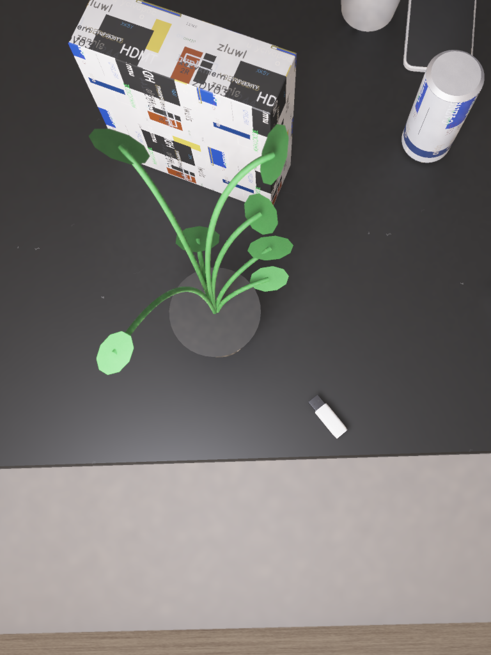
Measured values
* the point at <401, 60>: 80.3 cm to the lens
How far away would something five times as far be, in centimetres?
401.5 cm
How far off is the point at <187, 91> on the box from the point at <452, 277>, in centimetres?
about 34.1 cm
